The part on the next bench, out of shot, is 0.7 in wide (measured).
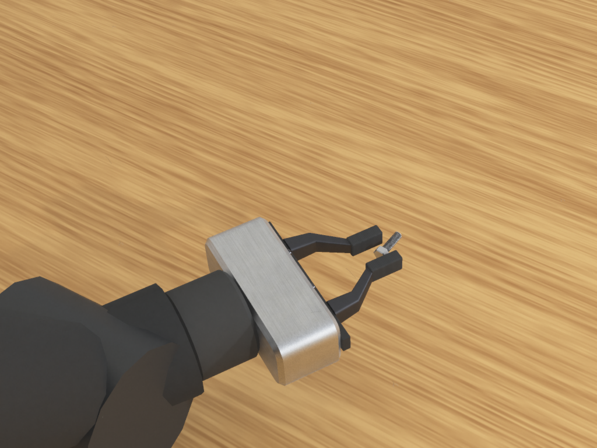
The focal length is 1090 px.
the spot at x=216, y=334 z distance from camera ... 27 in
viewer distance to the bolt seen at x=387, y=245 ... 29.6 in
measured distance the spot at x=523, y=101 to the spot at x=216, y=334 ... 20.5 in
